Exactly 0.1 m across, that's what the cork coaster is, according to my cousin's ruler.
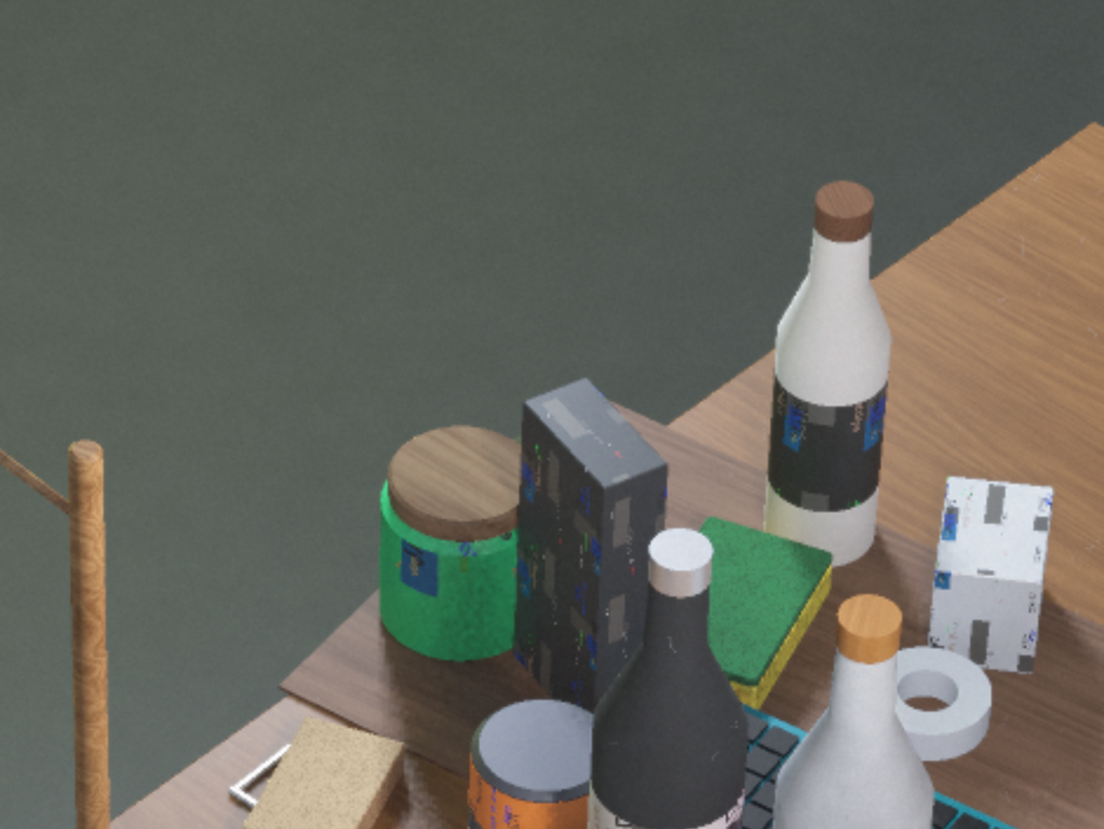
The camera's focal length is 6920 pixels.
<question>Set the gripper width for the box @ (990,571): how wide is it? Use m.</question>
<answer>roughly 0.05 m</answer>
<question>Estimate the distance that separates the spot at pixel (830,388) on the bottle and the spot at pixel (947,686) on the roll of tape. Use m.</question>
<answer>roughly 0.17 m</answer>
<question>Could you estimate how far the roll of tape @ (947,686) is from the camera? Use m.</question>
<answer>roughly 3.64 m</answer>
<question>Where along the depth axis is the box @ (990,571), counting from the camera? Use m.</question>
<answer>roughly 3.62 m</answer>
